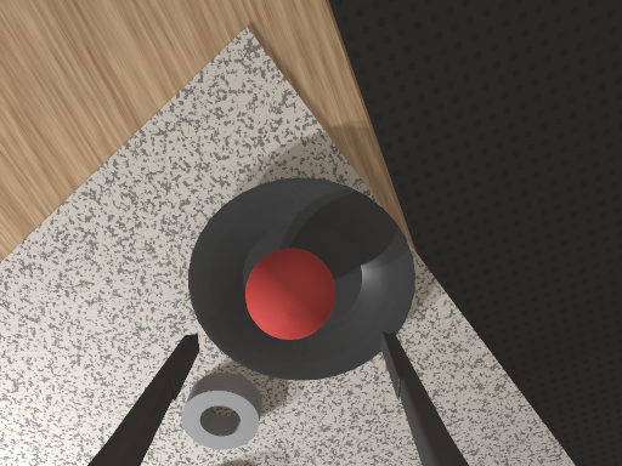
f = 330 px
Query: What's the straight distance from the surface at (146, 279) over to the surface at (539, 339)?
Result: I'd say 1.433 metres.
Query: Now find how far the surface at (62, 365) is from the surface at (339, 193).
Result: Close to 0.26 metres.
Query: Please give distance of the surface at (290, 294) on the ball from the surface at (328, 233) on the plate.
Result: About 0.061 metres, straight-line.
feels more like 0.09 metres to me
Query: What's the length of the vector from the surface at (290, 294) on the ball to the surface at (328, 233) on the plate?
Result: approx 0.061 metres
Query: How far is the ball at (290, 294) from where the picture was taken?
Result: The ball at (290, 294) sits about 0.18 metres away.
